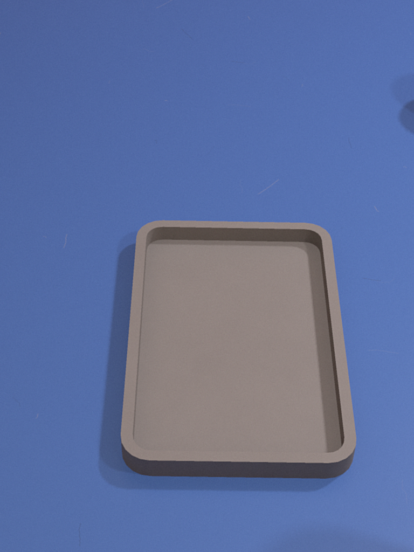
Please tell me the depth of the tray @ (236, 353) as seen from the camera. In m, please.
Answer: That's 0.598 m.
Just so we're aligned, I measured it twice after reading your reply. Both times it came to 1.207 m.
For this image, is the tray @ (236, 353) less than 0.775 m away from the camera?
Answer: nope
